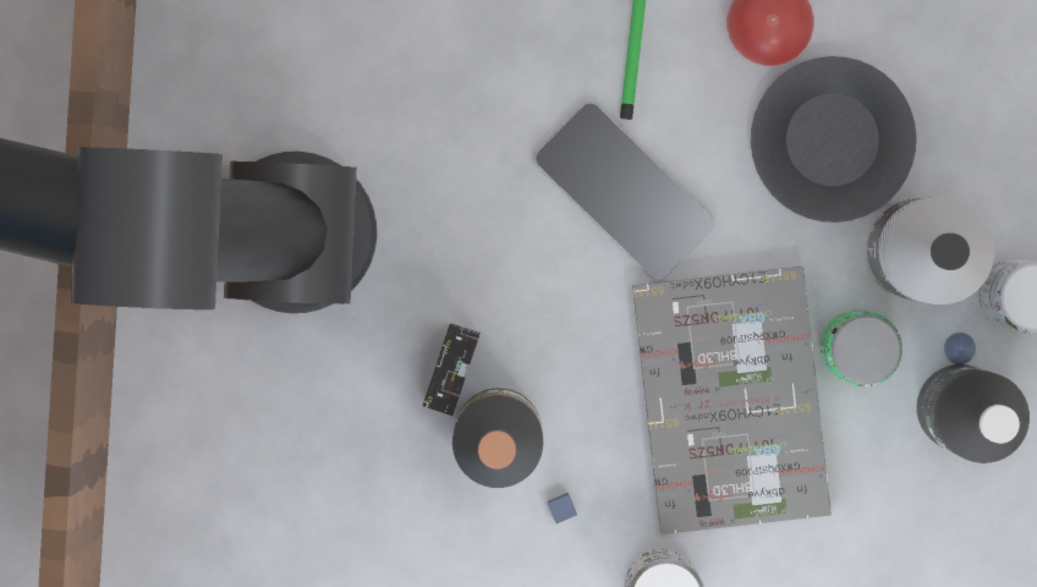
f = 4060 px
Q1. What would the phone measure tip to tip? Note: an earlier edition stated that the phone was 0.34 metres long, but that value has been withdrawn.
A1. 0.16 metres

